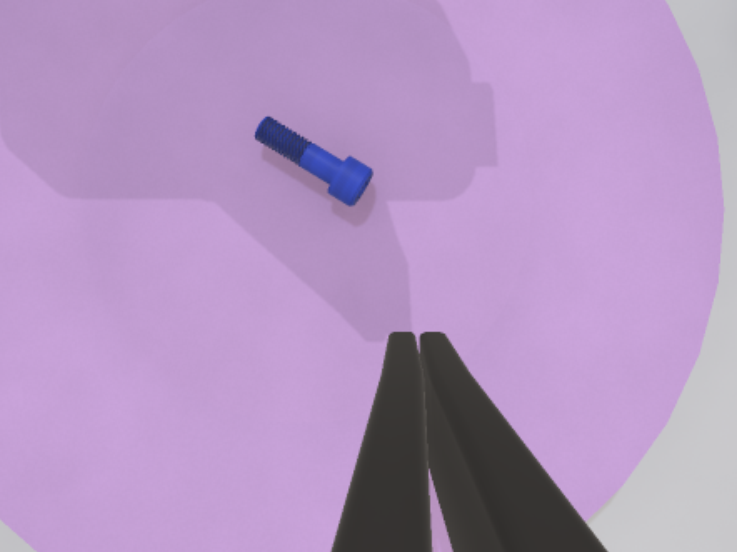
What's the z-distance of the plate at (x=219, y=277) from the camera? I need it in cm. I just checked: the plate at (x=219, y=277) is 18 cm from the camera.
18 cm
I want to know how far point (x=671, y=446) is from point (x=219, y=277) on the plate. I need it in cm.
16.6 cm
